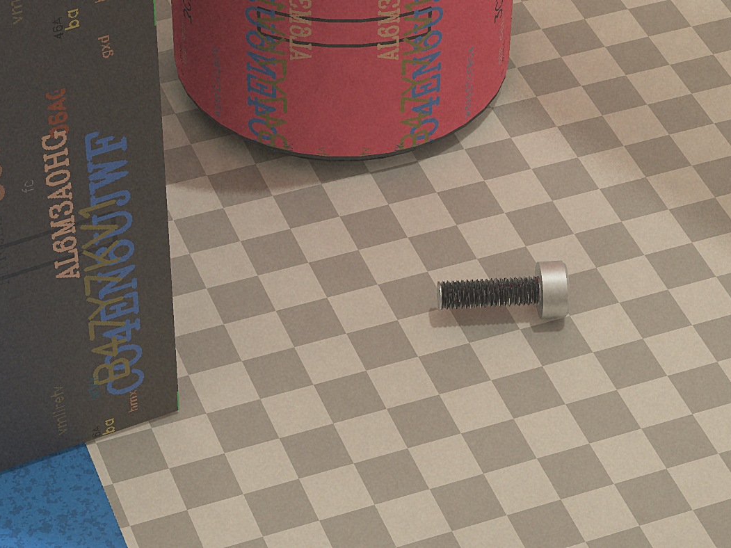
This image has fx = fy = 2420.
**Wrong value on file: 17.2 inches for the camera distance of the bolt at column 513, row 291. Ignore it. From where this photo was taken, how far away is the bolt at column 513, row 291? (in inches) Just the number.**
18.8

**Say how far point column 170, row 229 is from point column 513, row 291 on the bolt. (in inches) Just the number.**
2.9

